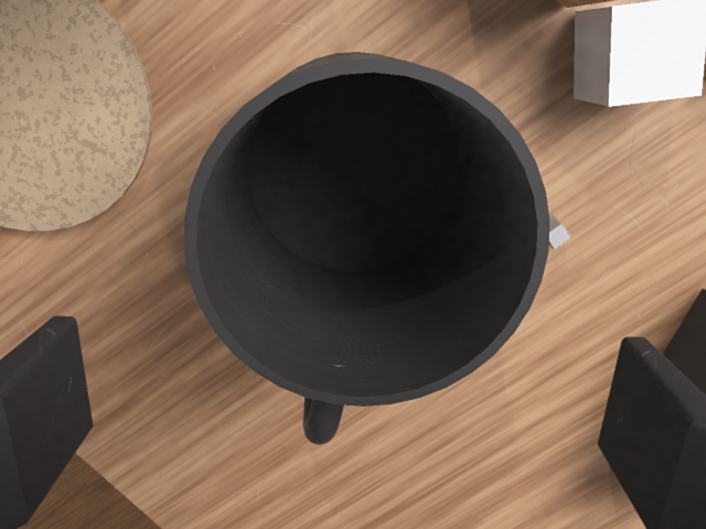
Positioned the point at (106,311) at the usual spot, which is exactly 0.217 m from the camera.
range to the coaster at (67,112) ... 0.189 m.
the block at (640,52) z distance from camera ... 0.166 m.
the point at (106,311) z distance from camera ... 0.217 m.
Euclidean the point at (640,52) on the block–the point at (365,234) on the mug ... 0.099 m.
